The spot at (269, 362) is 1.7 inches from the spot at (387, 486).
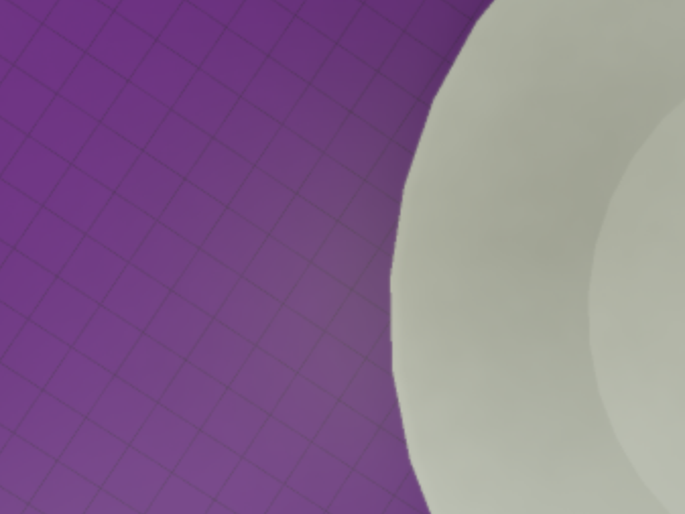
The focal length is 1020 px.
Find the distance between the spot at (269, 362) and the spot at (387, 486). 1.7 inches
